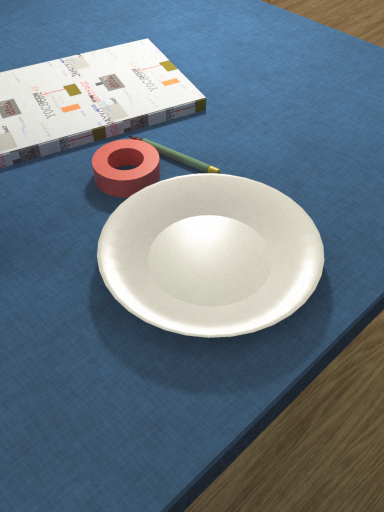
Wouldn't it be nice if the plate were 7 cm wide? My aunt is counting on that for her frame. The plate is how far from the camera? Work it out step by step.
True size ≈ 16.6 cm
Endpoints: (97, 255), (323, 255)
Size in the image = 323 − 97 = 226 px
Focal length ≈ 550 px
Depth = focal length × true size / size in the image = 550 × 16.6 / 226 = 40.4 cm
